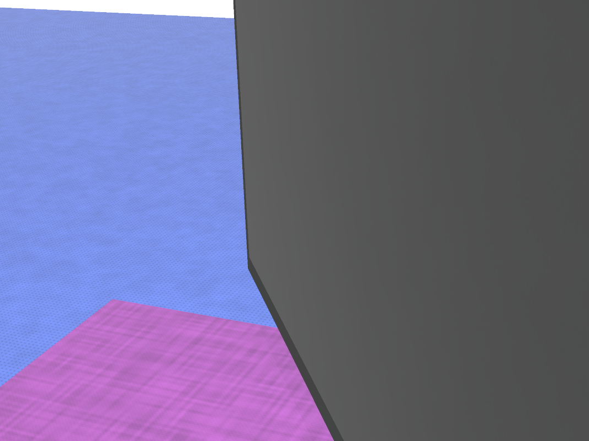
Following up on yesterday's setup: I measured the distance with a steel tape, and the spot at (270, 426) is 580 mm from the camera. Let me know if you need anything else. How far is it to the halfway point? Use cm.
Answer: 29
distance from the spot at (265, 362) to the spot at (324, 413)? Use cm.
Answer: 20.1
